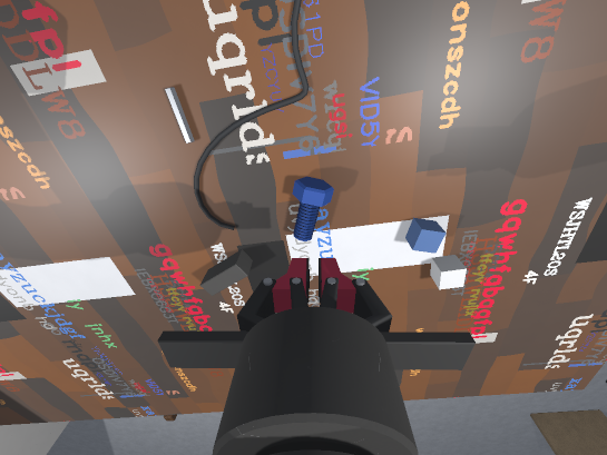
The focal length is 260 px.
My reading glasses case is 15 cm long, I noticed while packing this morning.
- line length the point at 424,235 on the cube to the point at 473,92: 12.1 cm
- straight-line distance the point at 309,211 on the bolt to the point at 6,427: 245.6 cm
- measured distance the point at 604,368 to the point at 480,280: 261.2 cm
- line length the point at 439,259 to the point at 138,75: 32.5 cm
